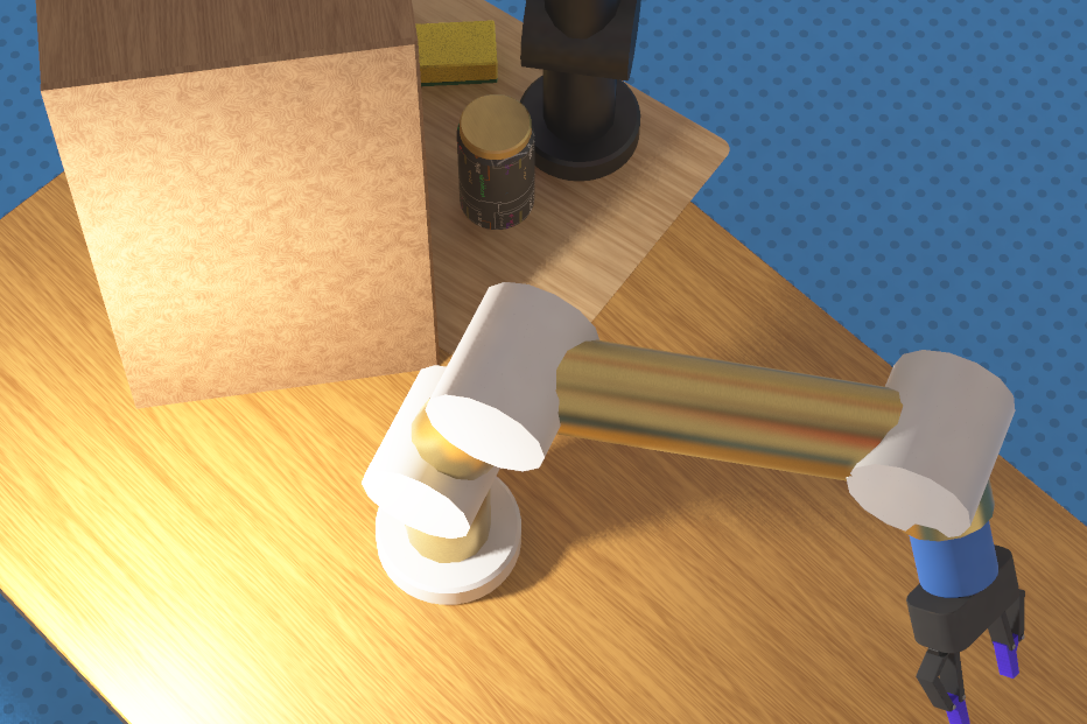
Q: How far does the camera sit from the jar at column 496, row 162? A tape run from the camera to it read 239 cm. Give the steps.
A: Distance = 239.0 cm (as stated)
There's nothing to calculate: the depth is 239.0 cm.
